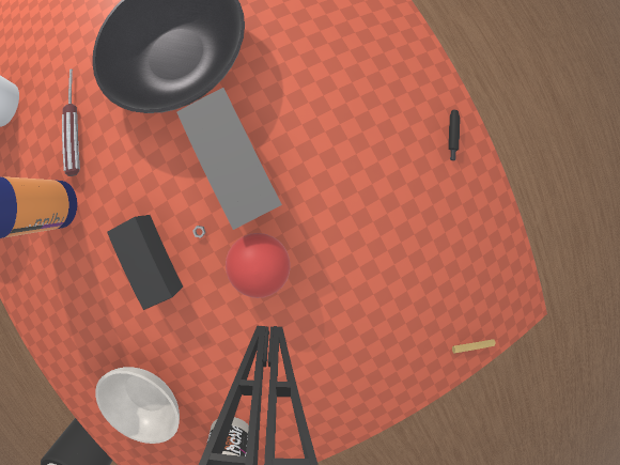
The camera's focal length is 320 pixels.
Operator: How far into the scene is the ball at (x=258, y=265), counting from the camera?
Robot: The ball at (x=258, y=265) sits about 22.8 centimeters away.
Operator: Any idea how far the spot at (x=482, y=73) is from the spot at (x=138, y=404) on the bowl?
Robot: I'd say 123 centimeters.
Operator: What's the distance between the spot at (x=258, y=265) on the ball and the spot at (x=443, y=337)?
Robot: Roughly 21.2 centimeters in a straight line.
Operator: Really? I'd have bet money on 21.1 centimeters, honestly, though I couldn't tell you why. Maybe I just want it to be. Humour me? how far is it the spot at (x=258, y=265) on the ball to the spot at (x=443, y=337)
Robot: It comes to 21.2 centimeters.
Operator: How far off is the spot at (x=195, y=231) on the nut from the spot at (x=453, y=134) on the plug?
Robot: Somewhere around 25.3 centimeters.
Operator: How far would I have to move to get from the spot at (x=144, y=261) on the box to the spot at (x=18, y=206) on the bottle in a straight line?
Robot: That's roughly 11.4 centimeters.
